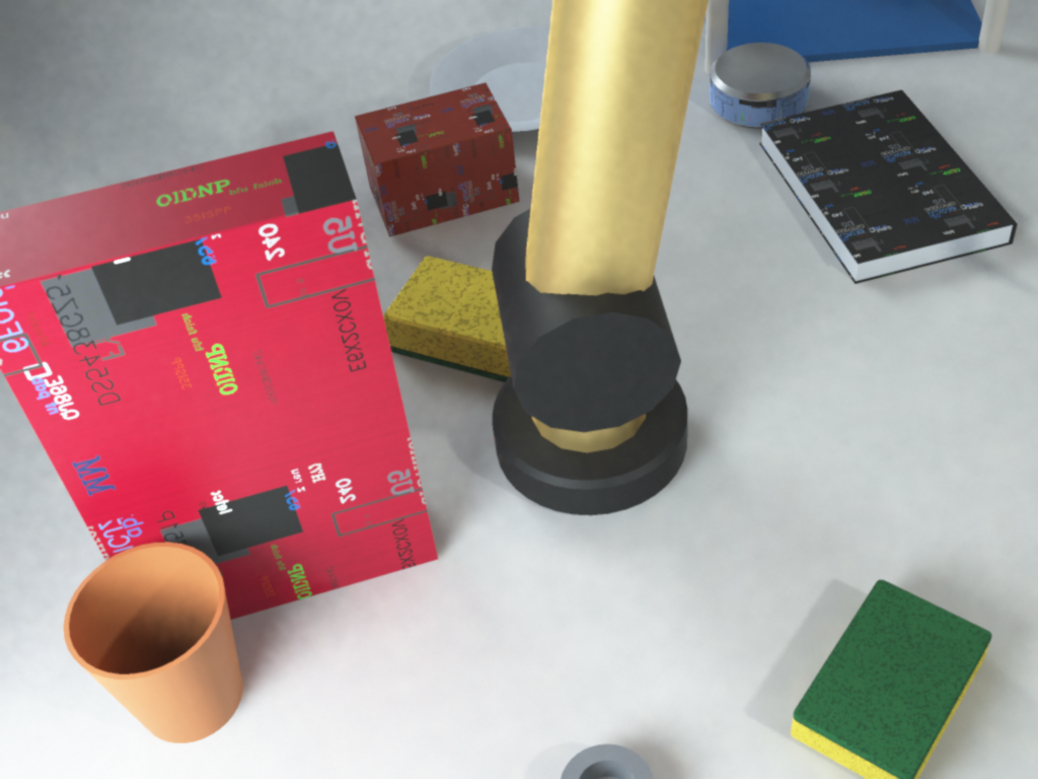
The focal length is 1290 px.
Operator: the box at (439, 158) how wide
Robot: about 11.7 centimeters
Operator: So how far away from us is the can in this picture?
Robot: about 108.6 centimeters
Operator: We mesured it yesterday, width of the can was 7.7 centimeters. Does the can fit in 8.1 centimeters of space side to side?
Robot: yep
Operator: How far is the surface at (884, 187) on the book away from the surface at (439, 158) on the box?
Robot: about 32.3 centimeters
